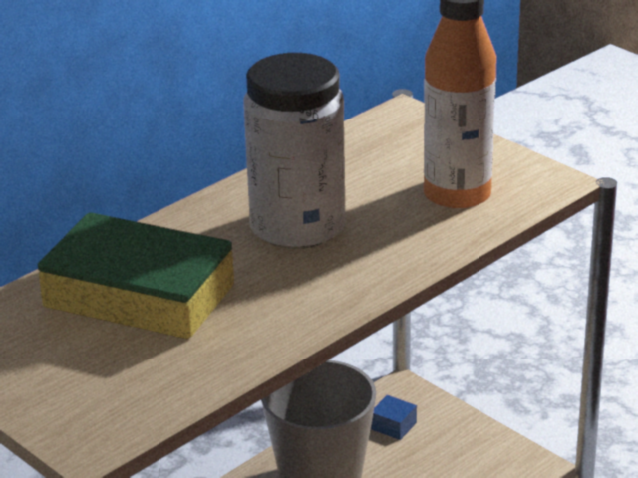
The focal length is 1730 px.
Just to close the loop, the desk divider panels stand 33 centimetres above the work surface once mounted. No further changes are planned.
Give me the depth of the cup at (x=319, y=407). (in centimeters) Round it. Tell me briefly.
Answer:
Somewhere near 138 centimetres.
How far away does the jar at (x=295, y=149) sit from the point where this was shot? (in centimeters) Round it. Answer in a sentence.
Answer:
The depth is 113 centimetres.
